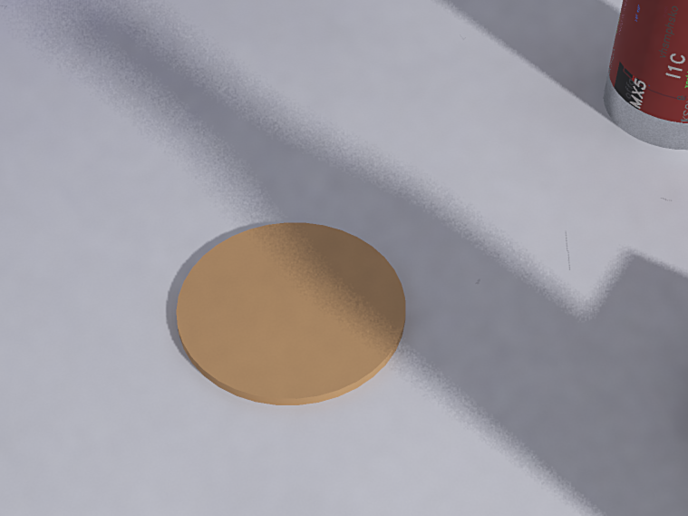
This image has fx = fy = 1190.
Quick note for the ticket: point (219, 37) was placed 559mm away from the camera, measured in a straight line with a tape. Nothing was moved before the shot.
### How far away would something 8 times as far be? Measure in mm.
4472mm

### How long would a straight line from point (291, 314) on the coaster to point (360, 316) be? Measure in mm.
26mm

